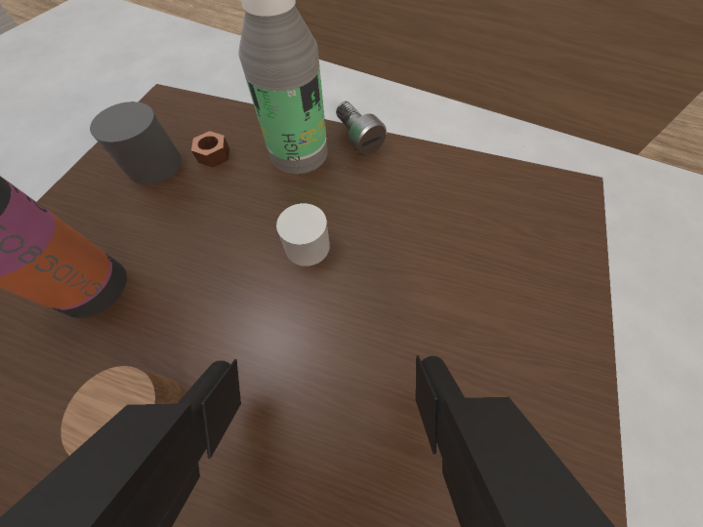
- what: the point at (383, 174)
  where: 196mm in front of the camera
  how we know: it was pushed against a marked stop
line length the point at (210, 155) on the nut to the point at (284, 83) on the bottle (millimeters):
74
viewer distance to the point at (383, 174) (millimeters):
196
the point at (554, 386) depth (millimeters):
136
